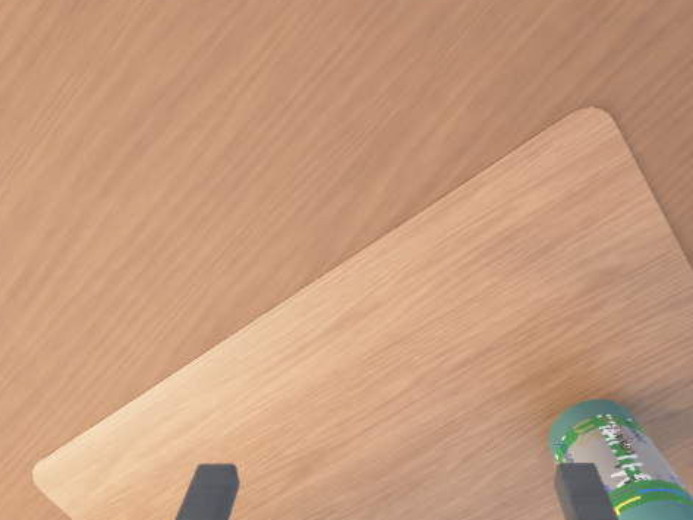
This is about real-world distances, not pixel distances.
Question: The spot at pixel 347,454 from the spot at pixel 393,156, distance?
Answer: approx. 17.4 centimeters

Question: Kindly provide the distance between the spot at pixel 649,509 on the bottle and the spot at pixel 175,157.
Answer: approx. 26.6 centimeters

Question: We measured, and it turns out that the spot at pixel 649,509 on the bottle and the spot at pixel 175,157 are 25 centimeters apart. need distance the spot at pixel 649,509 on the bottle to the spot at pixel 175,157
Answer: 25 centimeters

